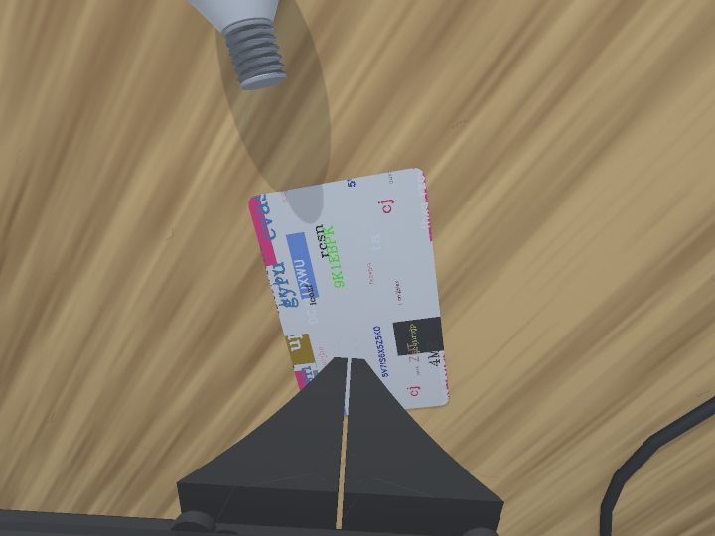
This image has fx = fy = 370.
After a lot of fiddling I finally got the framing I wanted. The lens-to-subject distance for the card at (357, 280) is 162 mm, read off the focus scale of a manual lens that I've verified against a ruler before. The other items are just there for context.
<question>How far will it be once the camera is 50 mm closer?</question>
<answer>It works out to 112 mm.</answer>
